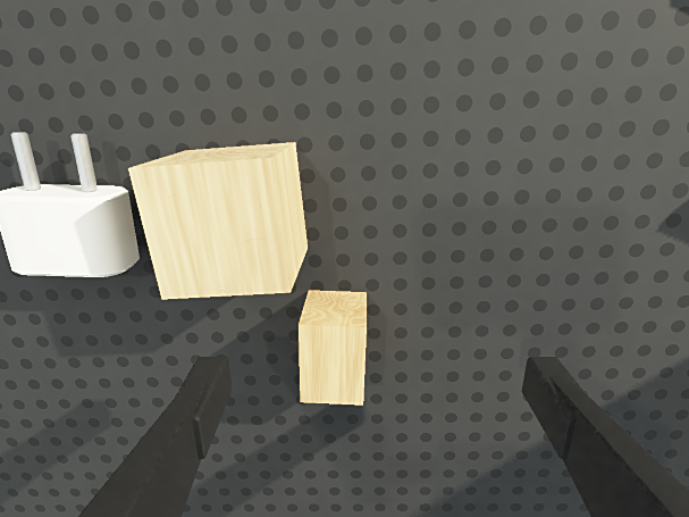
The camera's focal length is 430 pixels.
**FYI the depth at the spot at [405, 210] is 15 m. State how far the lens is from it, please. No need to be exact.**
That 15 m doesn't fit this picture. I'd estimate 15 cm.

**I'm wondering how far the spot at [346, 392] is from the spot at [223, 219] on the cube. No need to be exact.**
approx. 7 cm

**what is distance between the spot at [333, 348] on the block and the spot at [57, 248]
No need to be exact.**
approx. 9 cm

